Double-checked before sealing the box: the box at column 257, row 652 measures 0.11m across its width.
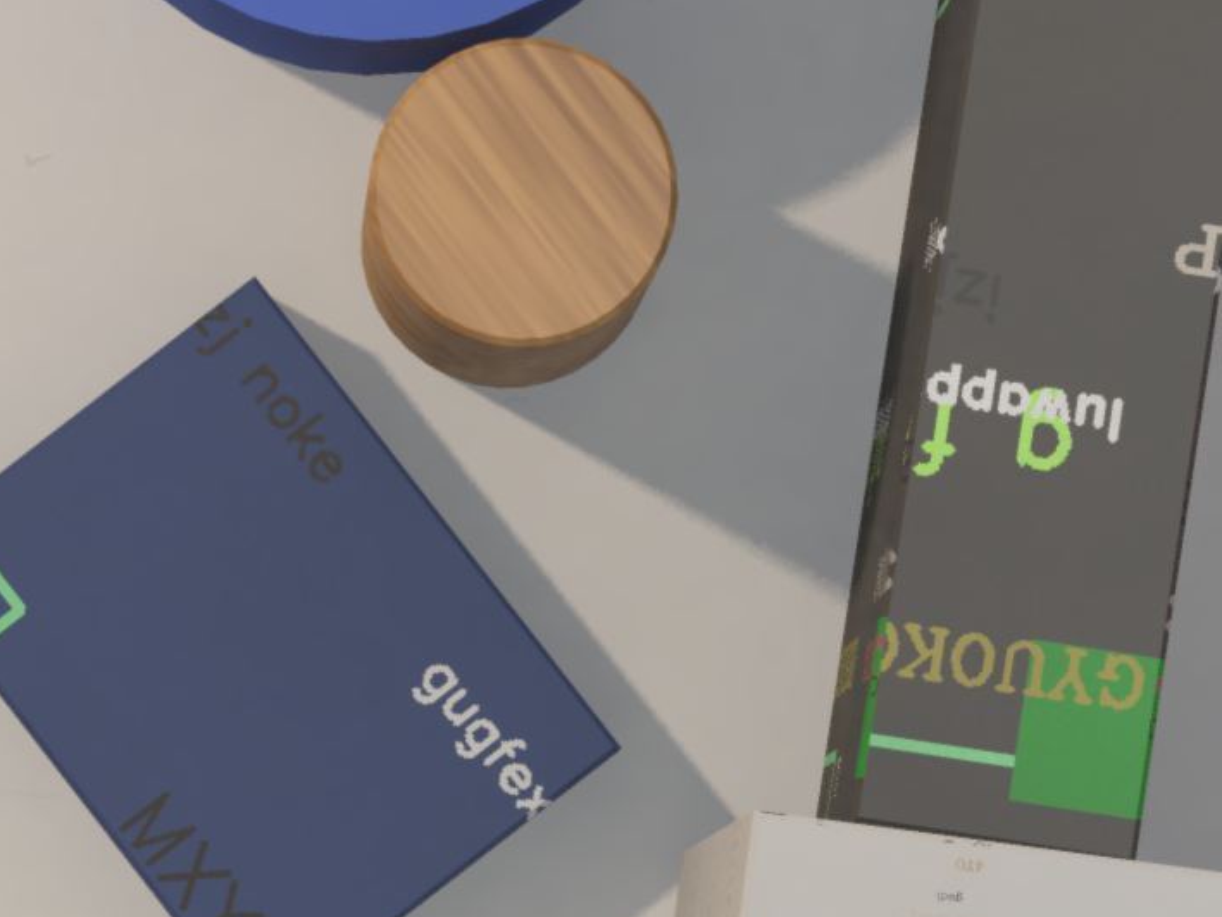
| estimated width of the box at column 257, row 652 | 0.11m |
